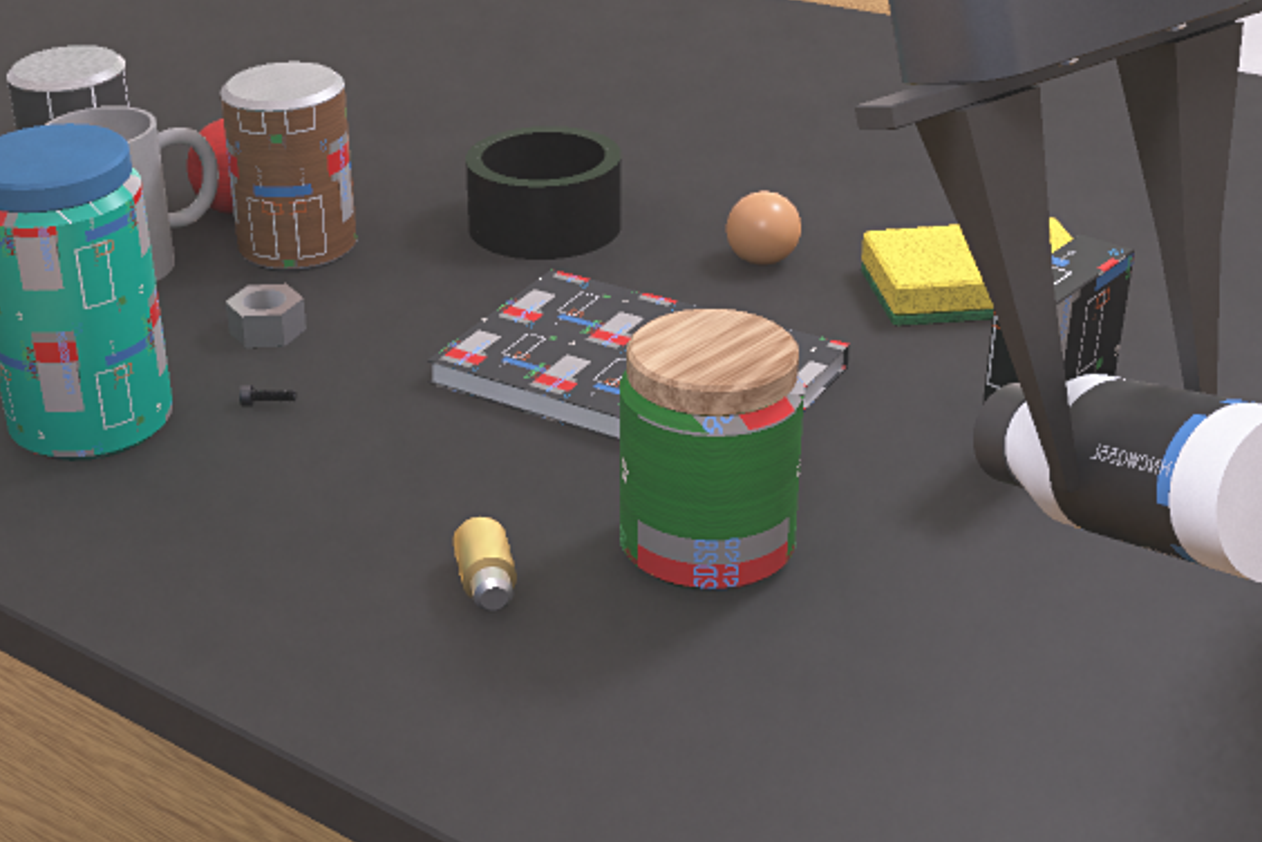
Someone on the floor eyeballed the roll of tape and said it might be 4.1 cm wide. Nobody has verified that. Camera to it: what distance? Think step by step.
Physical span ≈ 9.2 cm
Edge pixels: (468, 192), (620, 192)
Apparent span = 620 − 468 = 152 px
Focal length ≈ 1810 px
Depth = focal length × physical span ÷ apparent span = 1810 × 9.2 ÷ 152 = 109.6 cm
